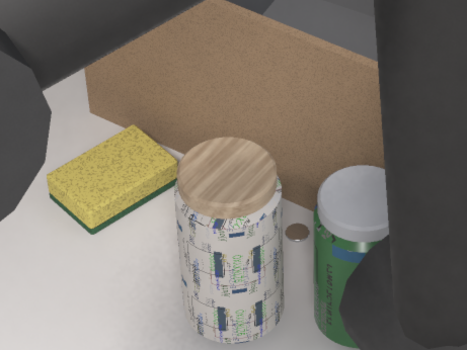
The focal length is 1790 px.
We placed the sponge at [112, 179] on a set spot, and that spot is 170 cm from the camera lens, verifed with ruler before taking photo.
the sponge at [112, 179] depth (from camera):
170 cm
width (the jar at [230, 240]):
9 cm
